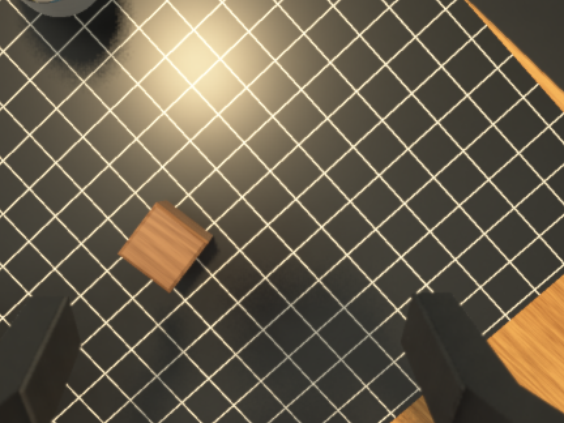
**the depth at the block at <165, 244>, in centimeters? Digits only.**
17

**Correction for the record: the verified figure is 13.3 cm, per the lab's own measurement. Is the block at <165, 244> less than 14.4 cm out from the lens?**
Yes

